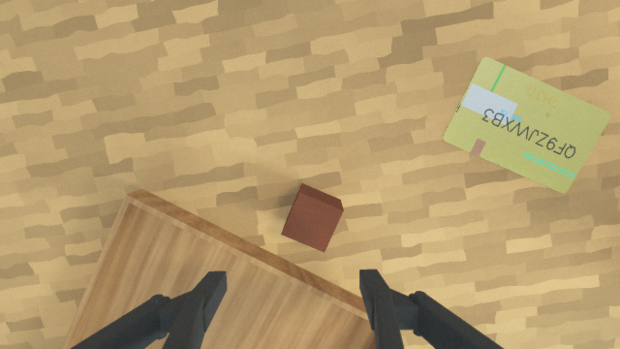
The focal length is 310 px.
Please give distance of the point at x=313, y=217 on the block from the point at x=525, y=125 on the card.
Measured in 3D, the distance from the point at x=313, y=217 on the block to the point at x=525, y=125 on the card is 14 cm.
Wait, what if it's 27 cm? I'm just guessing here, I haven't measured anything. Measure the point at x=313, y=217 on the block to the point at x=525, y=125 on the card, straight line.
Between the point at x=313, y=217 on the block and the point at x=525, y=125 on the card, the distance is 14 cm.
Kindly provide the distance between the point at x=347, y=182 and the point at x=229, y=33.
Measured point to point, the point at x=347, y=182 and the point at x=229, y=33 are 11.6 cm apart.
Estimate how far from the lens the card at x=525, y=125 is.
The distance from the camera to the card at x=525, y=125 is 19 cm.
